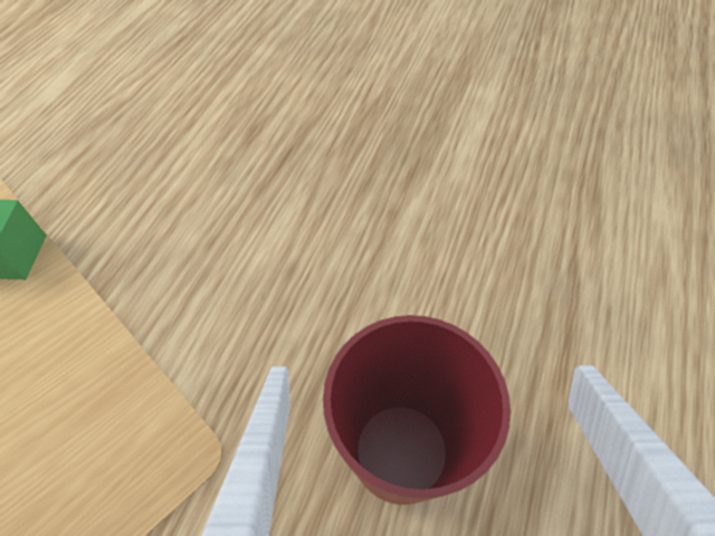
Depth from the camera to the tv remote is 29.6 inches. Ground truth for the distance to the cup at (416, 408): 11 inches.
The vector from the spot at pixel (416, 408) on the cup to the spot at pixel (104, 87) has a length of 14.6 inches.
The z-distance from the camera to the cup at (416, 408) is 11 inches.
